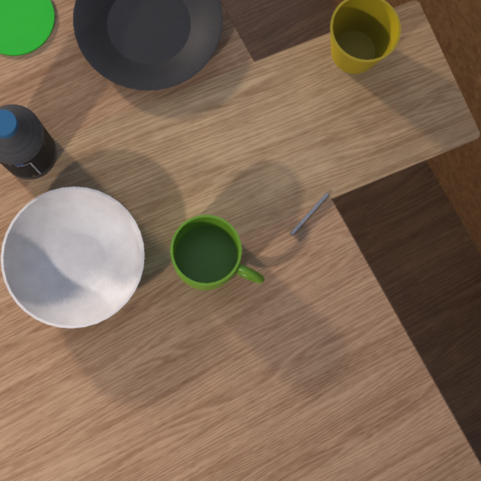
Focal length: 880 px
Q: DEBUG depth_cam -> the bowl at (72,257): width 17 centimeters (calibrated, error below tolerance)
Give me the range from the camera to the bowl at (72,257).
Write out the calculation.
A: Physical span ≈ 17.0 cm (your figure)
Endpoints: (21, 308), (122, 206)
Span in the image = √((122 − 21)² + (308 − 206)²) = 144 px
Distance = focal length × physical span ÷ span in the image = 880 × 17.0 ÷ 144 = 103.9 cm
